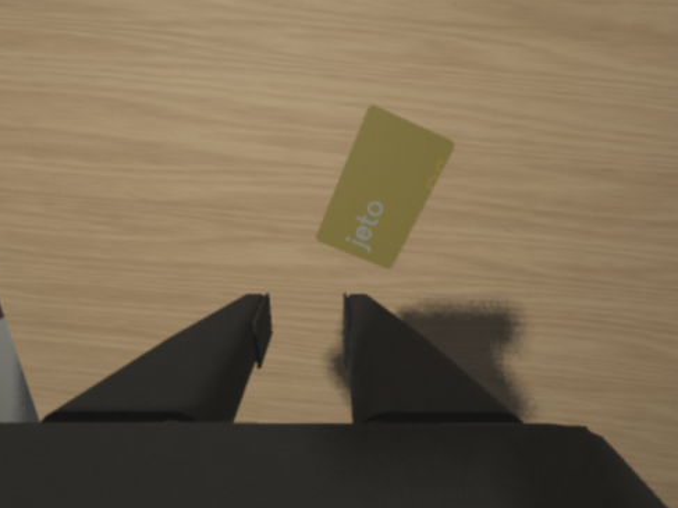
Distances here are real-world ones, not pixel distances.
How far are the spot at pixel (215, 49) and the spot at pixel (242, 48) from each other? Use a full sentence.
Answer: The spot at pixel (215, 49) and the spot at pixel (242, 48) are 15 mm apart.
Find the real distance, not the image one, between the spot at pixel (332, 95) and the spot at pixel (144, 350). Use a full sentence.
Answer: As the crow flies, the spot at pixel (332, 95) to the spot at pixel (144, 350) is 226 mm.
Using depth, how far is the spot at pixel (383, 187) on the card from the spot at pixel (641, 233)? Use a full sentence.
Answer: The 3D distance between the spot at pixel (383, 187) on the card and the spot at pixel (641, 233) comes to 163 mm.
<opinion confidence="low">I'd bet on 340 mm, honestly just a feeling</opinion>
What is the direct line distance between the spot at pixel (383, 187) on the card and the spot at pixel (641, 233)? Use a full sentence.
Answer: The 3D distance between the spot at pixel (383, 187) on the card and the spot at pixel (641, 233) comes to 163 mm.
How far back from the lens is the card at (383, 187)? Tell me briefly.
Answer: The depth of the card at (383, 187) is 183 mm.
